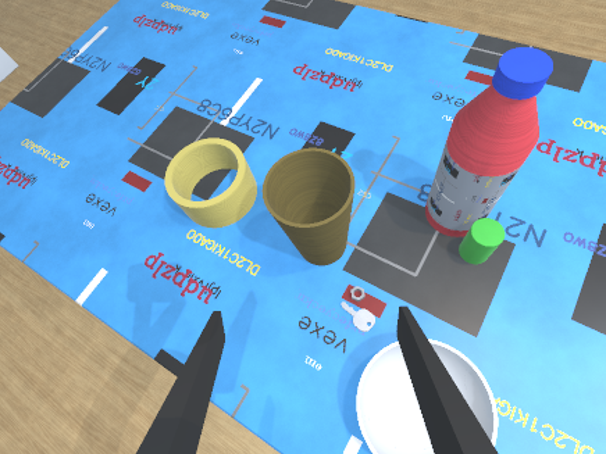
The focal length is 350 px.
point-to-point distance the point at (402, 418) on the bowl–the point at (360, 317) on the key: 9.3 cm
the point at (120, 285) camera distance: 40 cm
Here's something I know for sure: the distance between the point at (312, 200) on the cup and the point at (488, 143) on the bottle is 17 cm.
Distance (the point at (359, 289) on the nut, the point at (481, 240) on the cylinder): 12.4 cm
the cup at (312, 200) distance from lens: 36.6 cm
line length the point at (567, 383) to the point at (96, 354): 134.4 cm
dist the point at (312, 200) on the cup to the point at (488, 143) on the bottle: 17 cm
